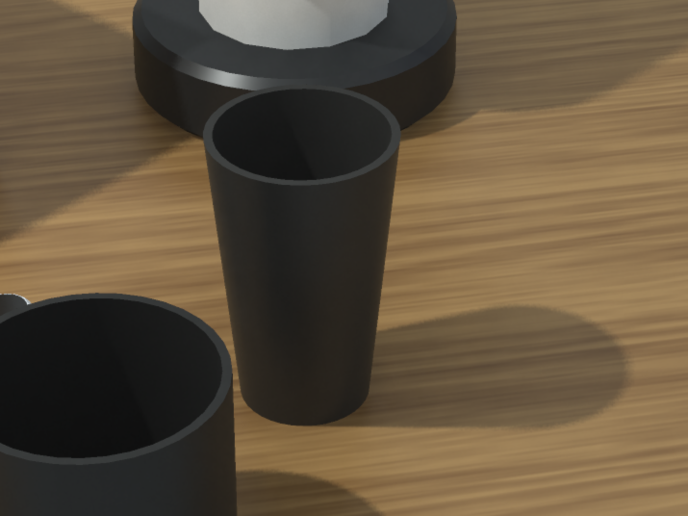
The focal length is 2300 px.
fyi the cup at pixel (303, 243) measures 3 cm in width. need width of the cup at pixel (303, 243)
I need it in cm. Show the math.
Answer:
Actual size ≈ 3.0 cm (from the question)
Answer: 3.0 cm
